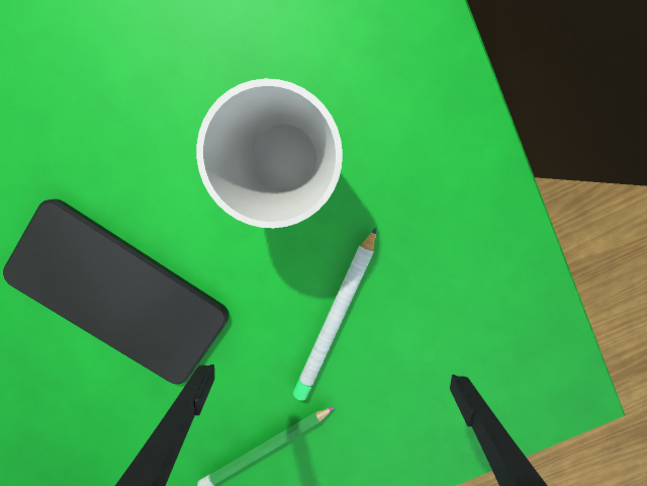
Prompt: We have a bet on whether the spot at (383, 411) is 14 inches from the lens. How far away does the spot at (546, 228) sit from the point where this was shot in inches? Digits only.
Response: 10.6

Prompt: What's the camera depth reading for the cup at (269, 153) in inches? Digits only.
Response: 10

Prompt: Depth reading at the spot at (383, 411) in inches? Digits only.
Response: 11.7

